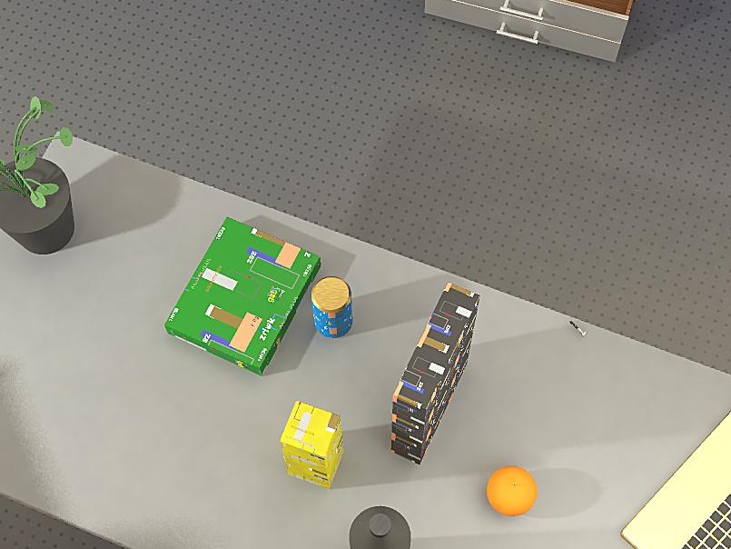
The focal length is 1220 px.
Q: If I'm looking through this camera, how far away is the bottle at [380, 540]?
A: around 5.5 feet
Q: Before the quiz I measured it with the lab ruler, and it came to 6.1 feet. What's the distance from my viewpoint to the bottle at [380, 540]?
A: 6.1 feet
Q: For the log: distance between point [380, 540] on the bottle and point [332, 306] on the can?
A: around 1.6 feet
